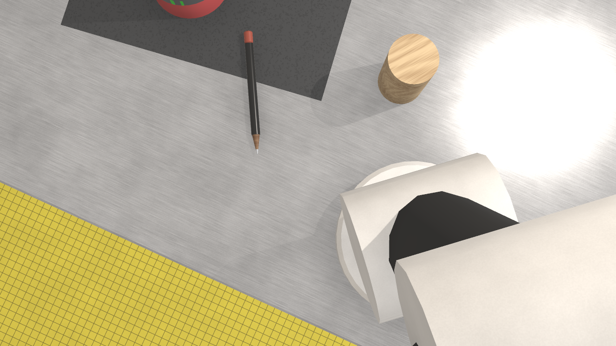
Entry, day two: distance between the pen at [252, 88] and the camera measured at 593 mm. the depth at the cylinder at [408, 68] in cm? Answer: roughly 52.8 centimetres
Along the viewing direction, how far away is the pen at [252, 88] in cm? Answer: 59.3 centimetres
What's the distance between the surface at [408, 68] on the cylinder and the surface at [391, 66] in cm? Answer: roughly 1.2 centimetres
